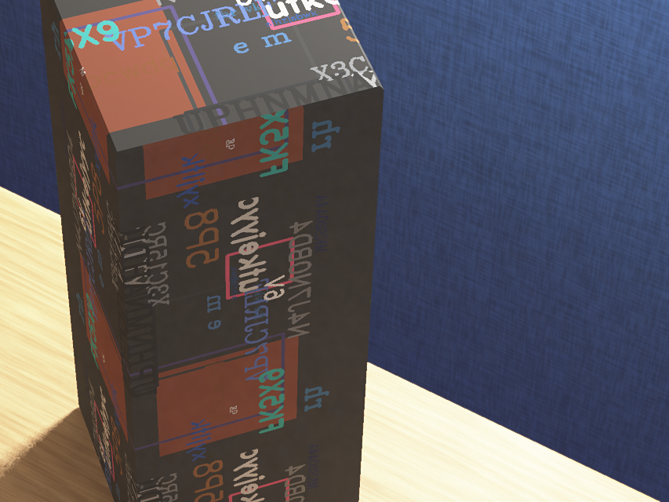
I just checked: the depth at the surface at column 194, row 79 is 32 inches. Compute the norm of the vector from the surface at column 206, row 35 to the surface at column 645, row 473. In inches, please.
41.5 inches
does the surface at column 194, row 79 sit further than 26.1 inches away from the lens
yes
